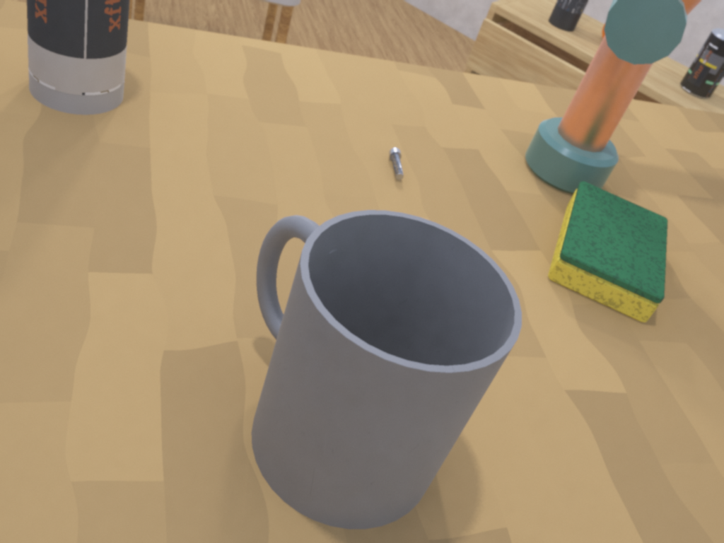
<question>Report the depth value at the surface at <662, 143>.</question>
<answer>Approximately 719 mm.</answer>
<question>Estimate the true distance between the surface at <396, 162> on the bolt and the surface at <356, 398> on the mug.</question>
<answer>Approximately 308 mm.</answer>
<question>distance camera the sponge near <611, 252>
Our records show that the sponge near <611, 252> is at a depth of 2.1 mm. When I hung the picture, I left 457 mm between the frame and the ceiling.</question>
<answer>Roughly 491 mm. The 2.1 mm figure must have the wrong number or unit.</answer>
